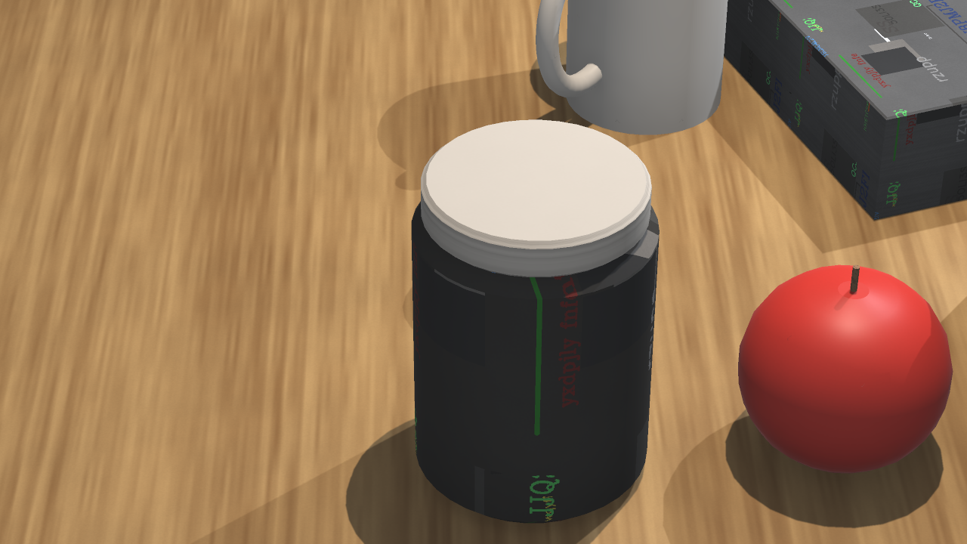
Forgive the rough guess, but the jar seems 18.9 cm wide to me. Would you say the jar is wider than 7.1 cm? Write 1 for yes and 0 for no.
1
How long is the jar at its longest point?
Roughly 14.3 cm.
